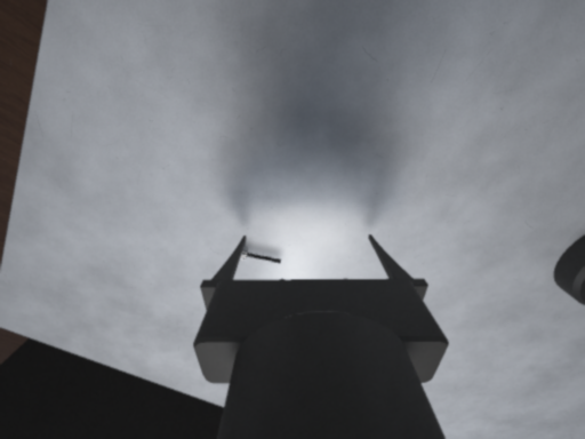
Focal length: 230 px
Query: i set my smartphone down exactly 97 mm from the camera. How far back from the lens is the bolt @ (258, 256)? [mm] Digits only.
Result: 202
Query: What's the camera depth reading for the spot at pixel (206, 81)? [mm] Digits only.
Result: 145
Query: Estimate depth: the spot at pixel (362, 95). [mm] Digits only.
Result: 146
